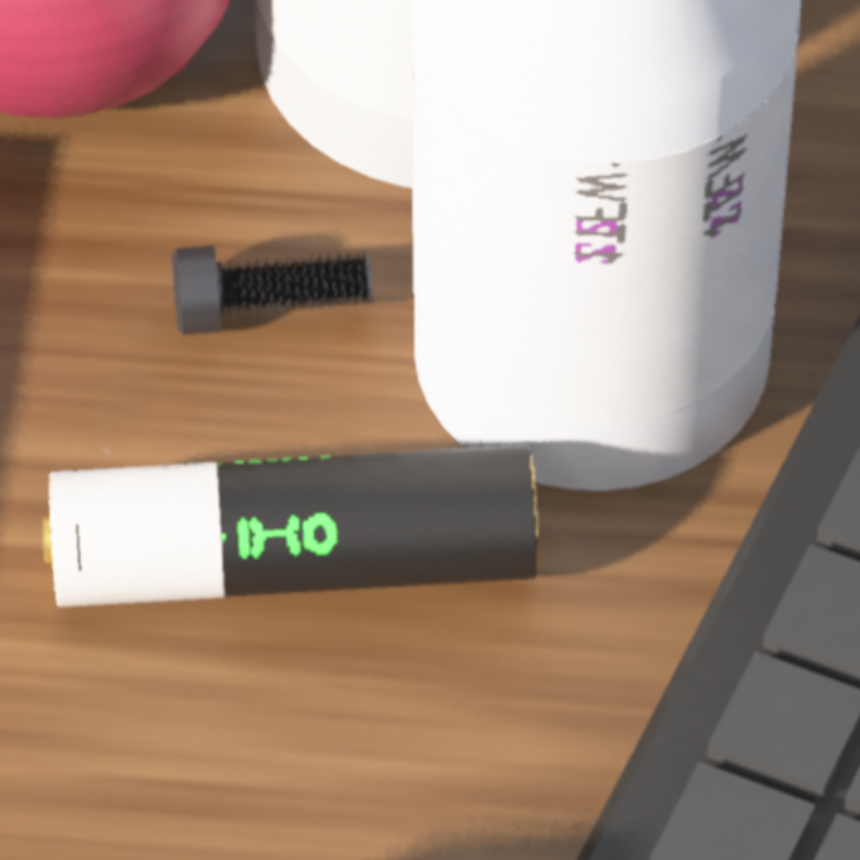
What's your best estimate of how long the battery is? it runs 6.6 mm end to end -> Roughly 6.6 cm. The 6.6 mm figure must have the wrong number or unit.
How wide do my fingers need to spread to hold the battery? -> 1.8 cm
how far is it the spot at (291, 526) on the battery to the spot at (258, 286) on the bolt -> 4.9 cm
